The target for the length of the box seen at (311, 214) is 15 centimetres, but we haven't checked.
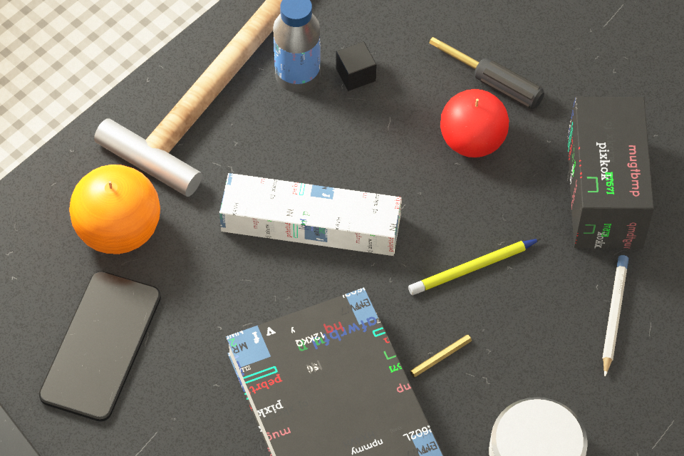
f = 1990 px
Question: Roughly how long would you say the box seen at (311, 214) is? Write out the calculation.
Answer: Depth ≈ 186.2 cm
Edge pixels: (222, 201), (398, 226)
Apparent size = √((398 - 222)² + (226 - 201)²) = 178 px
True size = depth · apparent size / focal length = 186.2 · 178 / 1990 = 16.7 cm
